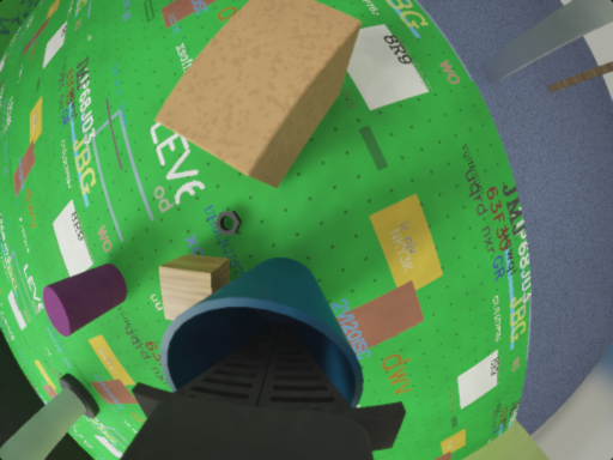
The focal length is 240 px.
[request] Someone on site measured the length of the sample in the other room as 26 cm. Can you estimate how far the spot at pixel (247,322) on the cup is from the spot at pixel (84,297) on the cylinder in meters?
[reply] 0.133 meters
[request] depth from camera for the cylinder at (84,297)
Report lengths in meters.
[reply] 0.119 meters
